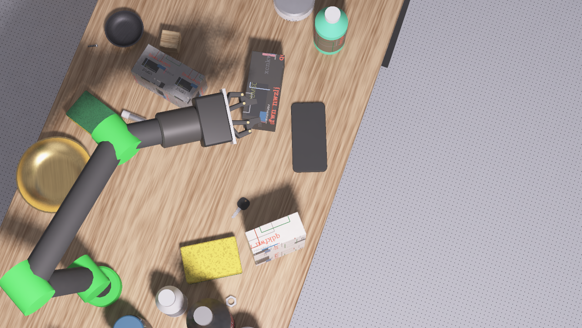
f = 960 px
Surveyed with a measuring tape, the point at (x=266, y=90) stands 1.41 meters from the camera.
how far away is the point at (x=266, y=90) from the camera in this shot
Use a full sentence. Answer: Measured from the camera, the point at (x=266, y=90) is 1.41 meters away.
